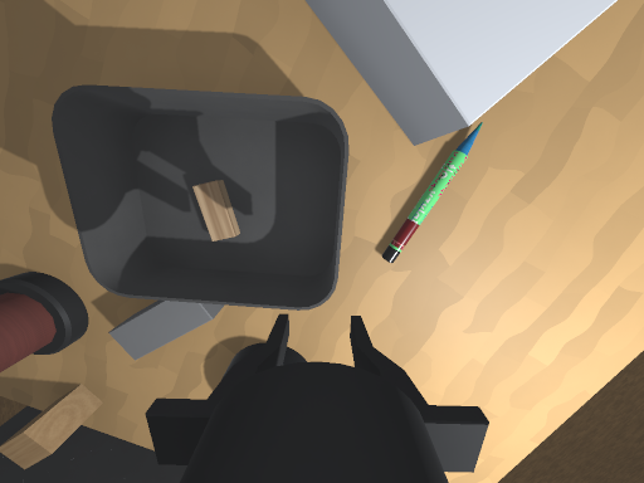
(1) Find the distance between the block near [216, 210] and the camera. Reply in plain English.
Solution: 7.6 in from the camera.
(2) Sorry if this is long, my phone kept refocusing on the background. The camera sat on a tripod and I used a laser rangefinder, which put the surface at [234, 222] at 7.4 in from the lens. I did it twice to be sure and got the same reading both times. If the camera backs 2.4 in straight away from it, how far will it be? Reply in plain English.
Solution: That would be 9.8 in.
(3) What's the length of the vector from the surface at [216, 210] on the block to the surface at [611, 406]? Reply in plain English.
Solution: Straight line: 81.5 in.
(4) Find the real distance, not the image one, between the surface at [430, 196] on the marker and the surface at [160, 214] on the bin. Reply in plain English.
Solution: Straight line: 8.8 in.
